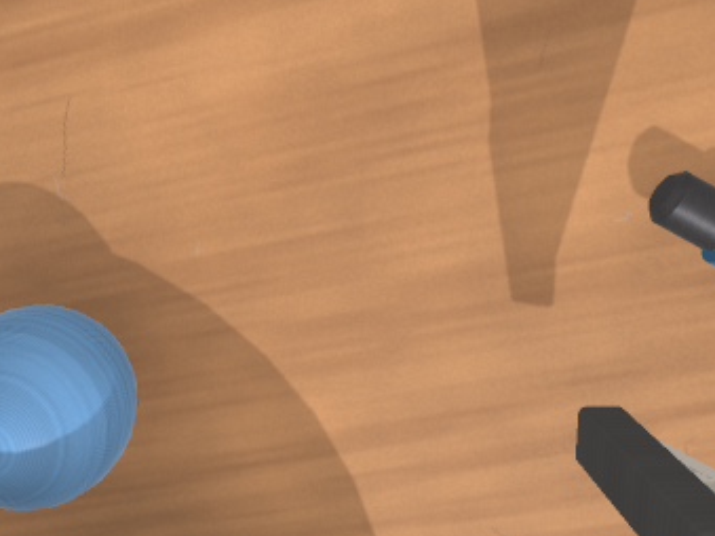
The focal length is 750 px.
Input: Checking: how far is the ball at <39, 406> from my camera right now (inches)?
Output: Around 5.2 inches.
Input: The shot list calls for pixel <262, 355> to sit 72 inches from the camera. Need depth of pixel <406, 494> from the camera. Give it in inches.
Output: Around 6.8 inches.
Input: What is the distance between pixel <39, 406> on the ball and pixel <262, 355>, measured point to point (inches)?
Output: Around 2 inches.
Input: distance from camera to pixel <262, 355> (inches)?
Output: Around 6.5 inches.
